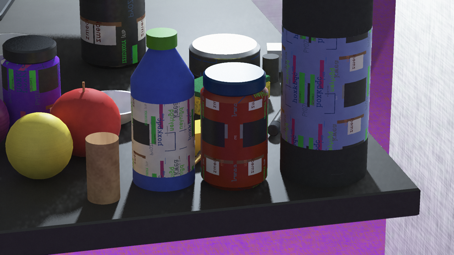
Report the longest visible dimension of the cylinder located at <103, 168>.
0.07m.

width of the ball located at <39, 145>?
0.07m.

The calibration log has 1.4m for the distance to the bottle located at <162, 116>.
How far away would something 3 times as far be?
4.2m.

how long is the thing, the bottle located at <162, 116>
0.16m.

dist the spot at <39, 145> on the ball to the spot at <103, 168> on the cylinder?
0.07m.

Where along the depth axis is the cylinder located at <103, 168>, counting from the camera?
1.39m.

